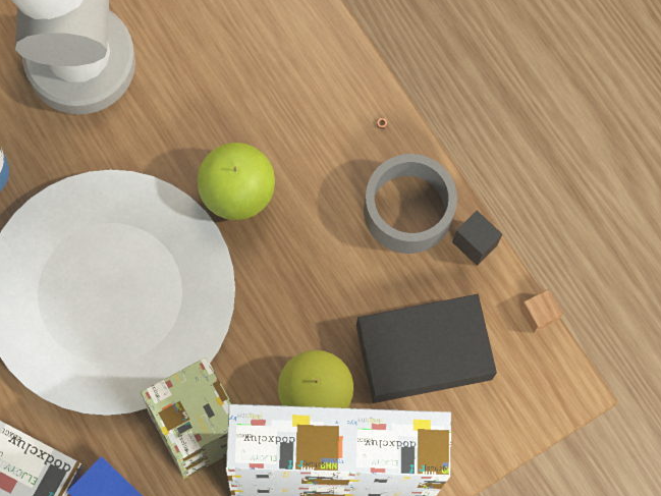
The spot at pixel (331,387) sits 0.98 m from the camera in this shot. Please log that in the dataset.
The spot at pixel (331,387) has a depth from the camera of 0.98 m.
